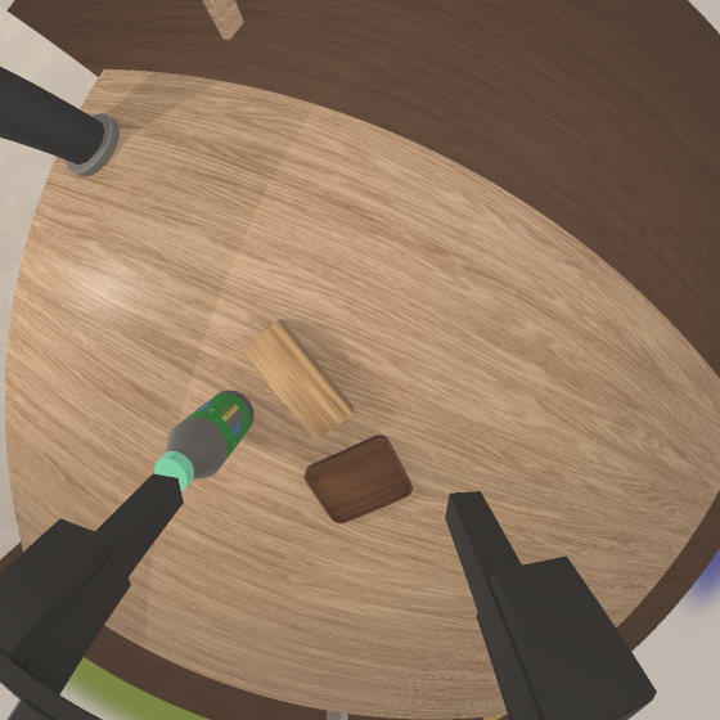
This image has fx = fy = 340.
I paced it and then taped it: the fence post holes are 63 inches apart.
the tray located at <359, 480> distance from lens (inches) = 15.1
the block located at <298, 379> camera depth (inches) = 13.3
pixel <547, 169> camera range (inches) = 45.5
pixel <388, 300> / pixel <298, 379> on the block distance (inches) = 4.8
